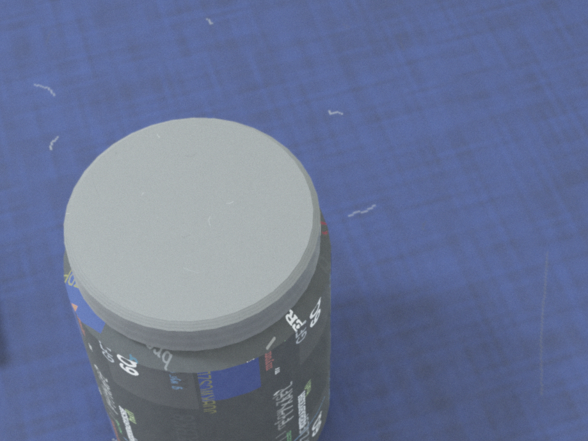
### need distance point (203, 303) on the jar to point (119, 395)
6cm

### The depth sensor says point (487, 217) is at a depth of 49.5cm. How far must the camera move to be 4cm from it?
45.5cm

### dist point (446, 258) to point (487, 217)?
2.6cm

